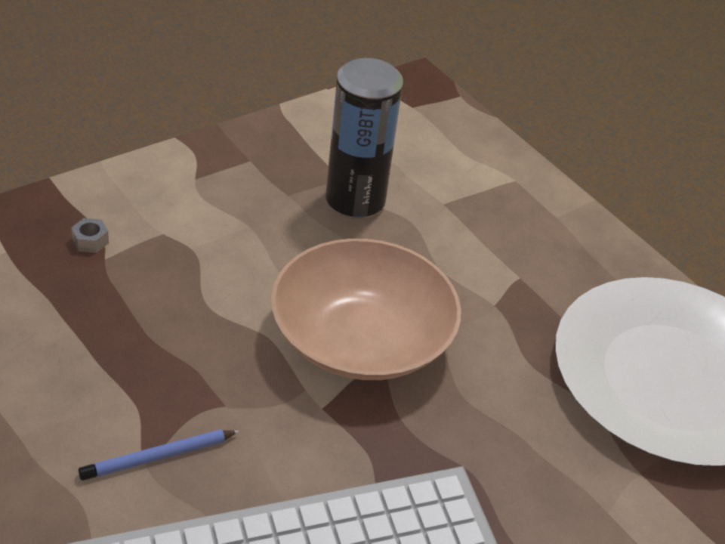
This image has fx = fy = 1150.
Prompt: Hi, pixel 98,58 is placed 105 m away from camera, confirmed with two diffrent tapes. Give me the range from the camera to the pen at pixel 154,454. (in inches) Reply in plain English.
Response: 31 in or so.

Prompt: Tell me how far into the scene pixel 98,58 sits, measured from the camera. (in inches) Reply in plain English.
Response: It looks closer to 105 in, so I'd double-check that 105 m.

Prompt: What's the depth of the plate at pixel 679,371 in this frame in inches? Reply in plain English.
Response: Somewhere near 35 in.

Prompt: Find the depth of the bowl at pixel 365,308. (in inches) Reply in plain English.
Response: Maybe 36 in.

